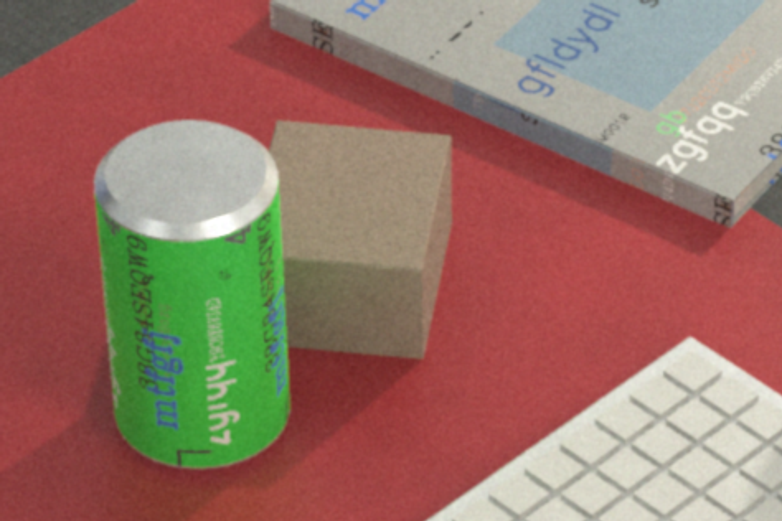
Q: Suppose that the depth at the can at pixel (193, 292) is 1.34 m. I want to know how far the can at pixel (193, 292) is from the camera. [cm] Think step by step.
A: Depth = 134.0 cm (your figure)
There's nothing to calculate: the depth is 134.0 cm.
